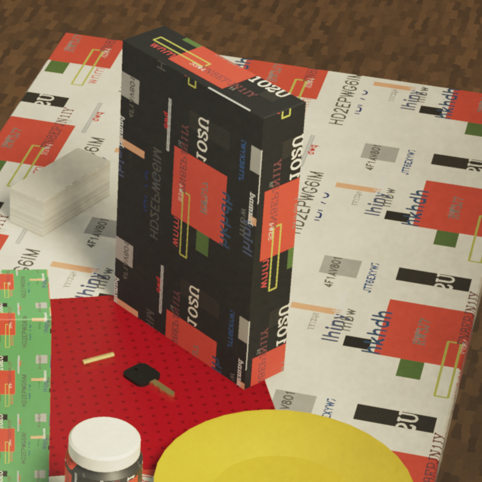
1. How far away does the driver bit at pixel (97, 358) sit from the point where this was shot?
202 centimetres
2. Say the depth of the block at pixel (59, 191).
221 centimetres
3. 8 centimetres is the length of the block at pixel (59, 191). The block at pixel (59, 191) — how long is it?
8 centimetres
